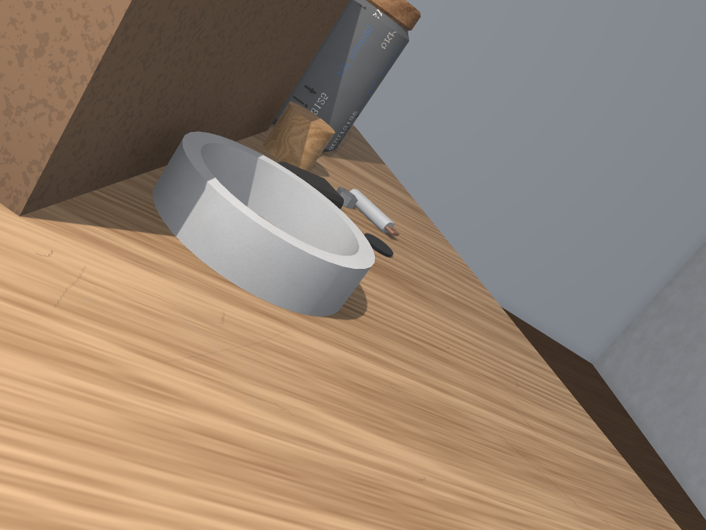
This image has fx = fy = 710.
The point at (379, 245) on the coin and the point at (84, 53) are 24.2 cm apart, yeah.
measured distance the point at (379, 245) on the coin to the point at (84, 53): 24.2 cm
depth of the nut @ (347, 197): 44.2 cm
